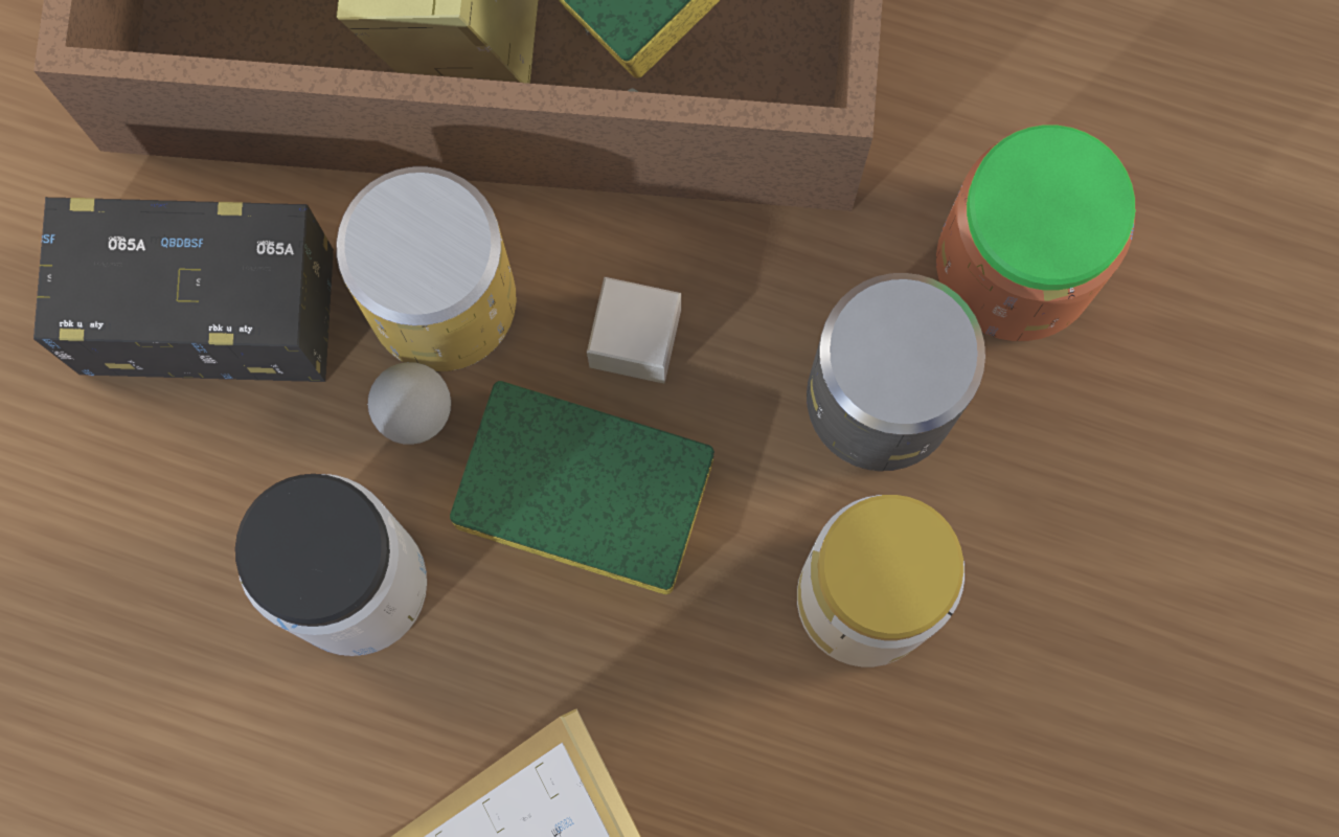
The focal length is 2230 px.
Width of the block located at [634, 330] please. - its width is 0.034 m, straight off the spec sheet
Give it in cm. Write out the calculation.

True size = 3.4 cm (as stated)
No estimate is needed, so the answer is 3.4 cm.
